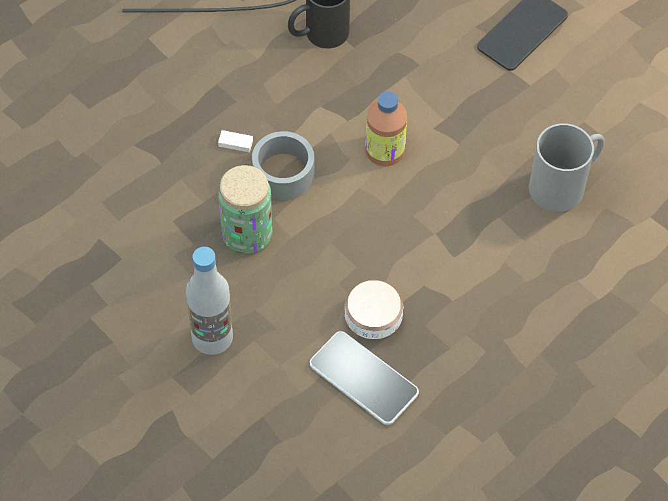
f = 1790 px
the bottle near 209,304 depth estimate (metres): 2.47
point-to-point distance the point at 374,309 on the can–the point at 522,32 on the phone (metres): 0.58
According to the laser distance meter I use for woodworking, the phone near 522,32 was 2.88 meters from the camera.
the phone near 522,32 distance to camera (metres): 2.88
